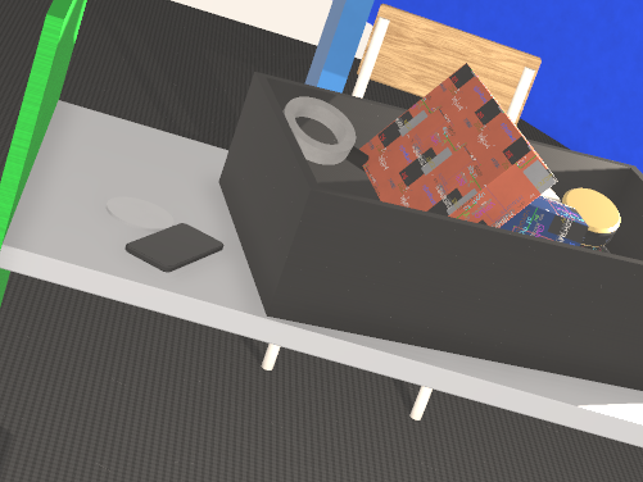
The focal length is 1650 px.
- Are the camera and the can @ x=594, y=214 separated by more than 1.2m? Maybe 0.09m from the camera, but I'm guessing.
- Yes
